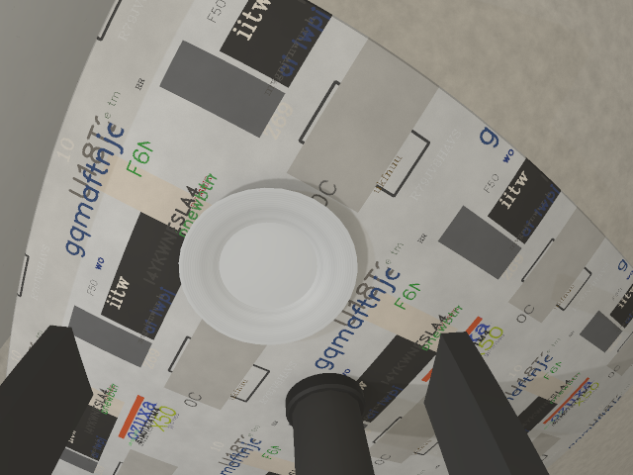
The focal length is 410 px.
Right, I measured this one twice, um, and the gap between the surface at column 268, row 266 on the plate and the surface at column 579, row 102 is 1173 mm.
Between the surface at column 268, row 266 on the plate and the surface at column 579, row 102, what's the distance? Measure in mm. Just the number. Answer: 1173
